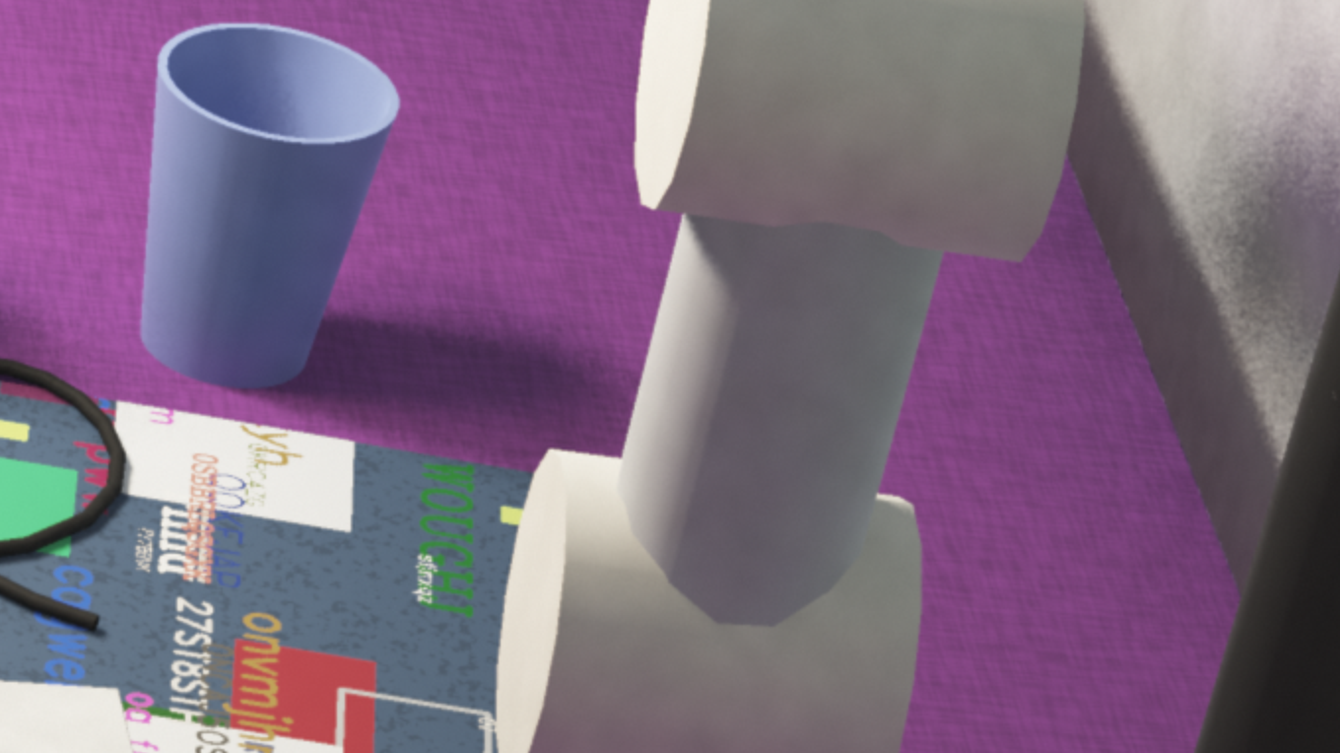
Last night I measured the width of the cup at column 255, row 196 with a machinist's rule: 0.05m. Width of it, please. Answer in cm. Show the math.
True span = 5.0 cm (from the question)
So the width is 5.0 cm.
